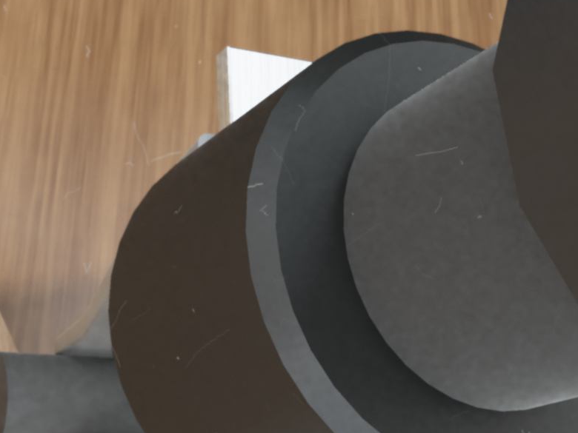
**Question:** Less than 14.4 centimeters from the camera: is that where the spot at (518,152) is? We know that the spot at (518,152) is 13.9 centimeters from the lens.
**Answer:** yes

